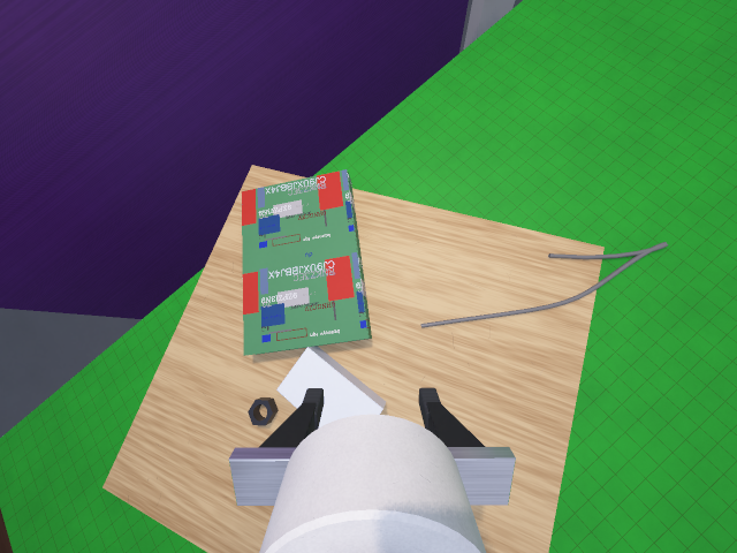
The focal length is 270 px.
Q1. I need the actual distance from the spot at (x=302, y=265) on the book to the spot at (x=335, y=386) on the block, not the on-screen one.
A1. 13.9 cm

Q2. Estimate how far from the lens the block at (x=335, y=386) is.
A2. 27 cm

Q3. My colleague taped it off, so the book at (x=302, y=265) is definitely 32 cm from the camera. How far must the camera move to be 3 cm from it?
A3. 29 cm

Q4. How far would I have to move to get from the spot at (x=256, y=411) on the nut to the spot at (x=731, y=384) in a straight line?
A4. 48.1 cm

